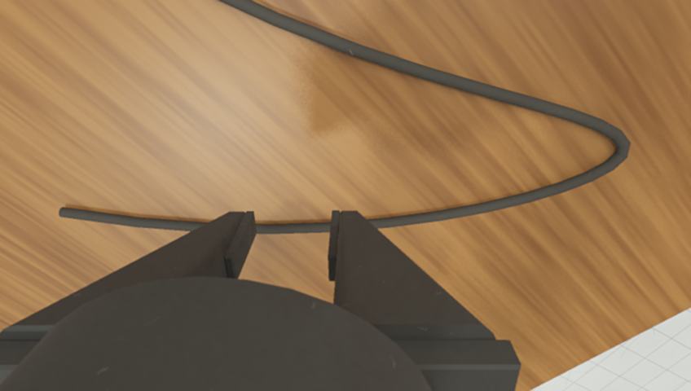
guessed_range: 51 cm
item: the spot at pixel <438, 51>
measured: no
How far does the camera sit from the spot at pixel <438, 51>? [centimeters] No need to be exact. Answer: 15
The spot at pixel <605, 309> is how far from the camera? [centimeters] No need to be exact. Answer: 21
